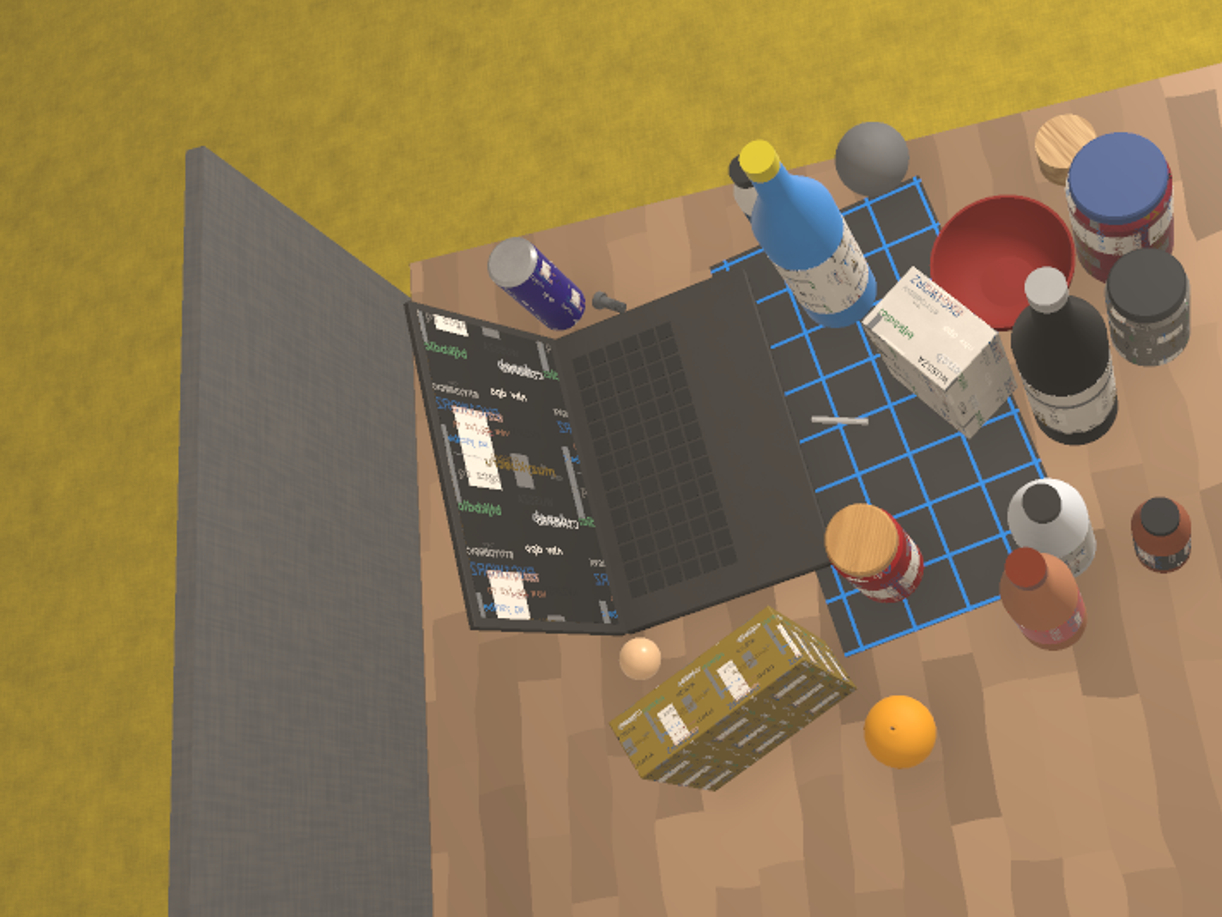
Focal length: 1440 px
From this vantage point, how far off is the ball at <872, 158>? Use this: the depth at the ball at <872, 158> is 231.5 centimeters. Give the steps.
Depth ≈ 231.5 cm, as given
Answer: 231.5 cm
